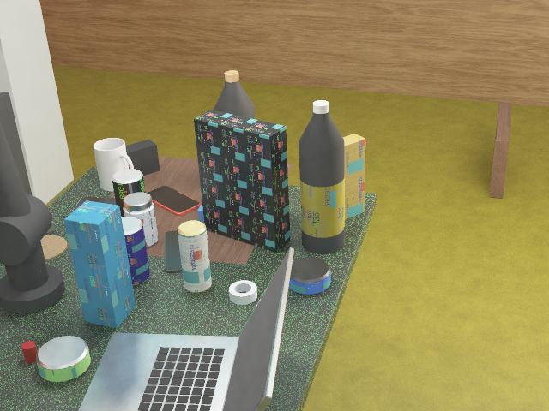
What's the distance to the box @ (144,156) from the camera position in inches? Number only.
74

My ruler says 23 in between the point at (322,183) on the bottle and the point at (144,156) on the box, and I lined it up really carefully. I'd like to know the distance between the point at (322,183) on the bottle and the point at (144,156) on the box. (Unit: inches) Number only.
23

